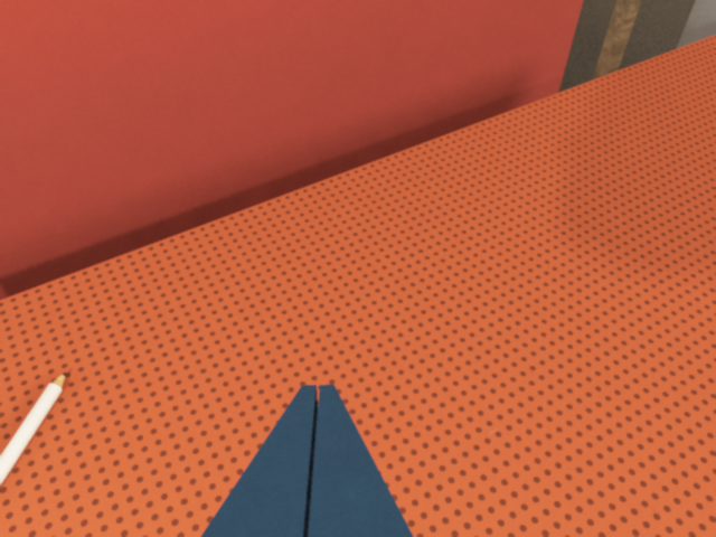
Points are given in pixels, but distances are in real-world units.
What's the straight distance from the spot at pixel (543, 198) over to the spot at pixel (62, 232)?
approx 50.1 cm
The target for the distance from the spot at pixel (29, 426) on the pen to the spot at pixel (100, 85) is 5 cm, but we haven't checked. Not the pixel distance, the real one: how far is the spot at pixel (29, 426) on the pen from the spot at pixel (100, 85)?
My estimate is 35.9 cm.
